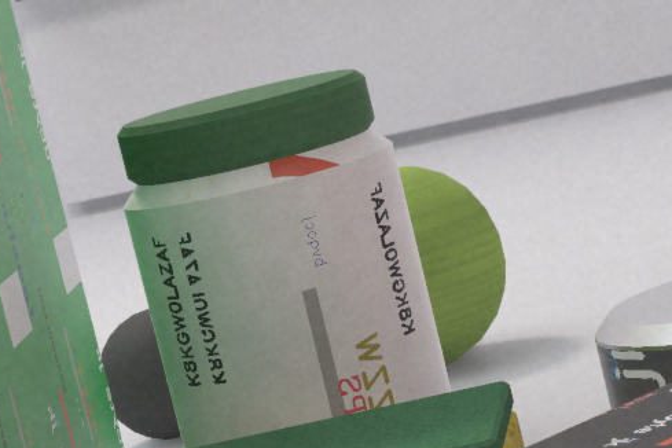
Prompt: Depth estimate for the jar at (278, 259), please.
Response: 718mm from the camera.

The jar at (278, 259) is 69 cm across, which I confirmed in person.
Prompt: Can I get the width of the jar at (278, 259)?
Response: 69 cm can't be right. It looks like about 69mm.

